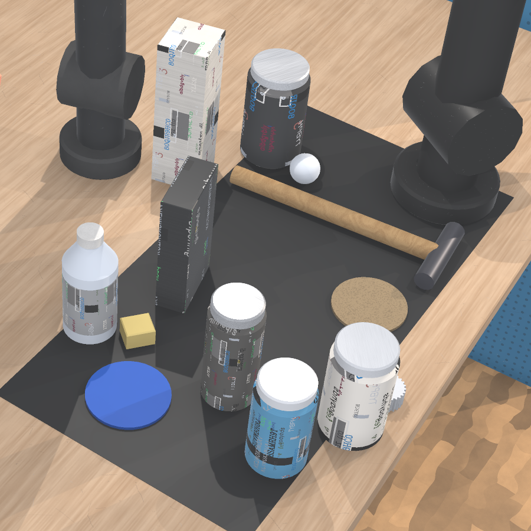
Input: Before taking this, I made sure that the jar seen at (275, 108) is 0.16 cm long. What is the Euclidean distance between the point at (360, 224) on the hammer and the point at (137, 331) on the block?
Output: 0.35 m.
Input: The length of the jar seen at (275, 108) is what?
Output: It looks closer to 0.16 m, so I'd double-check that 0.16 cm.
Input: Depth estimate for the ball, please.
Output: 1.76 m.
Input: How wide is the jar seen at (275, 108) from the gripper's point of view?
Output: 0.08 m.
